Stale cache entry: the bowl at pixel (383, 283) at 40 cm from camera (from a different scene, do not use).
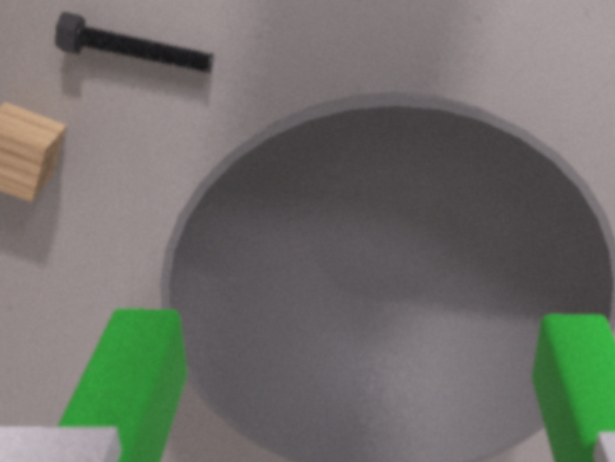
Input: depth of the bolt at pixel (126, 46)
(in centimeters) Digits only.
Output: 28.1
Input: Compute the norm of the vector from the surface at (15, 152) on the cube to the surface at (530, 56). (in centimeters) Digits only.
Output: 18.8
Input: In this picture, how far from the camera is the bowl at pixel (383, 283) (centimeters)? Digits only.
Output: 32.7
